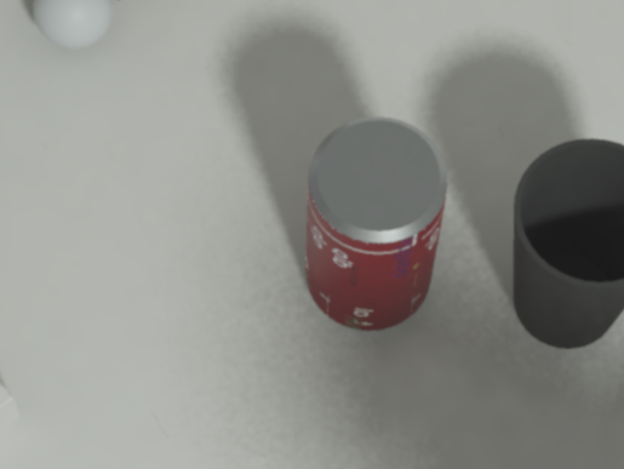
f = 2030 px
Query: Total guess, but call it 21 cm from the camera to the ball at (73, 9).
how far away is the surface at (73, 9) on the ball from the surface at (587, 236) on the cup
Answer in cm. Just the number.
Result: 29.8
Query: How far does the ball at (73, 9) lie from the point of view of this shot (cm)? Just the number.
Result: 108.1
